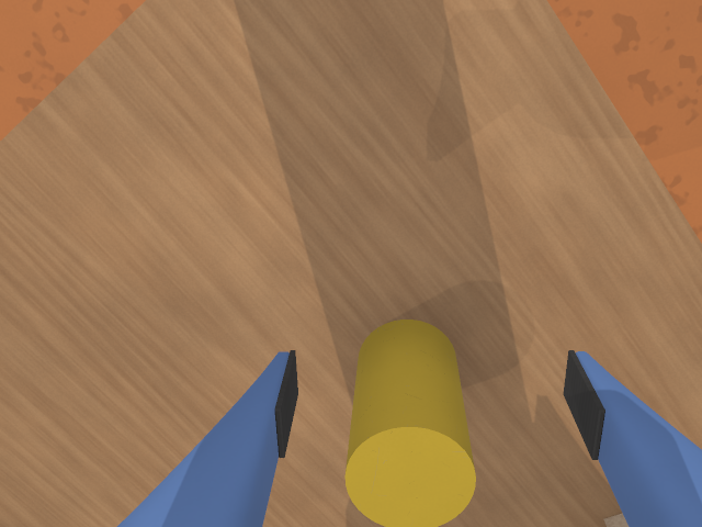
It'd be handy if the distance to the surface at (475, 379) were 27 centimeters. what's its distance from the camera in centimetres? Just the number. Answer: 26.4
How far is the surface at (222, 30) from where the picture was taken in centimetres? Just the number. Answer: 21.9
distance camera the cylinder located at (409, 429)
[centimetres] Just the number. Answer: 19.2
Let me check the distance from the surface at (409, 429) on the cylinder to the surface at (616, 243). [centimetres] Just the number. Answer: 11
